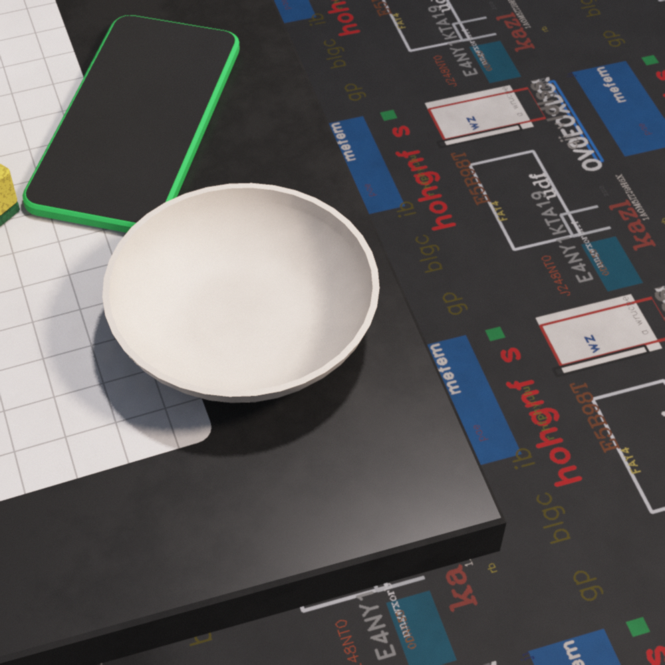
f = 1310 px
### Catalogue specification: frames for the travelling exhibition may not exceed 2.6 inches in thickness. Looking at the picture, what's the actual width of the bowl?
4.9 inches

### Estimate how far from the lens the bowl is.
25 inches

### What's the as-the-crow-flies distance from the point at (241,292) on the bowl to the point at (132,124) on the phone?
5 inches

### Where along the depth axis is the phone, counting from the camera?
27.5 inches

